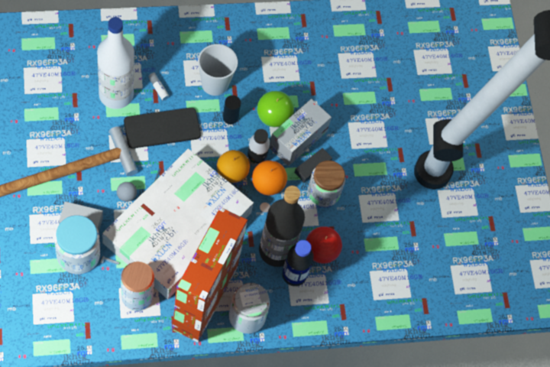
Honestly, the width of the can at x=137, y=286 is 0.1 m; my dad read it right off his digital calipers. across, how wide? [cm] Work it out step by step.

Actual size ≈ 10.0 cm (your figure)
There's nothing to calculate: the width is 10.0 cm.
